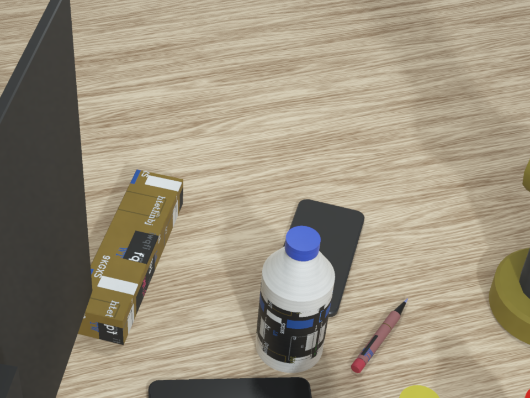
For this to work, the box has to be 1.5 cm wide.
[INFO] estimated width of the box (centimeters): 5.9
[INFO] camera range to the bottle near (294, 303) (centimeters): 91.9
